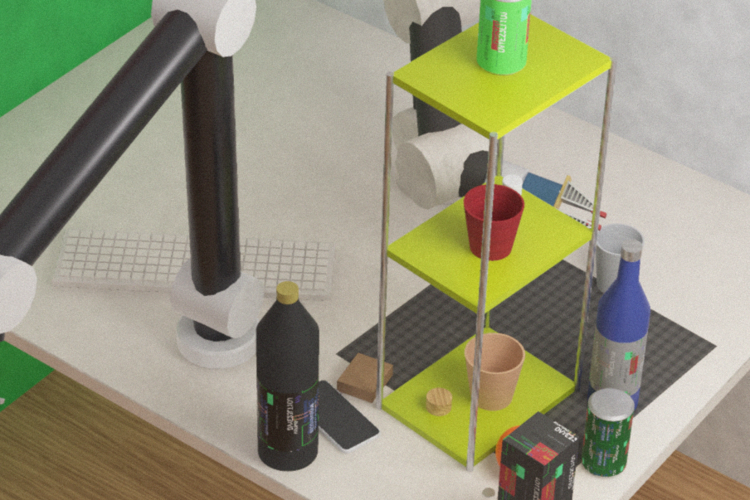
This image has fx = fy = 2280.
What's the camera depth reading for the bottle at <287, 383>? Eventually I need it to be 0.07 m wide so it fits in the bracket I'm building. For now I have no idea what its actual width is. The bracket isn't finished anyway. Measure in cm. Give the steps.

Real span ≈ 8.7 cm
Endpoints: (256, 376), (318, 376)
Span in the image = 318 - 256 = 62 px
Depth = focal length × real span / span in the image = 2280 × 8.7 / 62 = 319.9 cm
